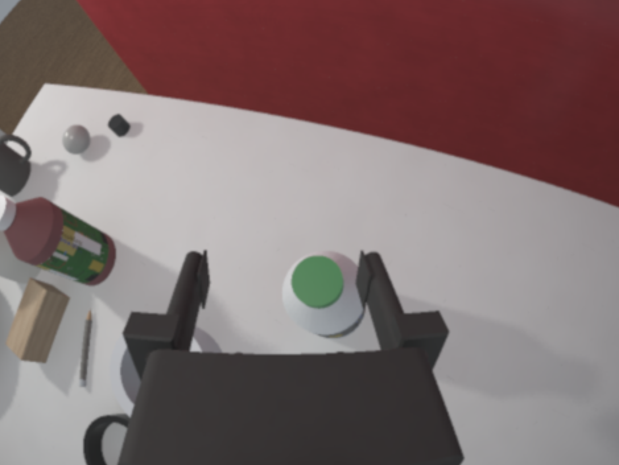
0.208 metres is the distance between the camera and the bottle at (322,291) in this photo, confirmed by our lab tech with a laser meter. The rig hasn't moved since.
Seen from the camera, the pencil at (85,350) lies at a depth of 0.341 metres.
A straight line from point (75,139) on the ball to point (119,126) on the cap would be 0.067 metres long.
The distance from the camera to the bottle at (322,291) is 0.208 metres.
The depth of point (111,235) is 0.391 metres.
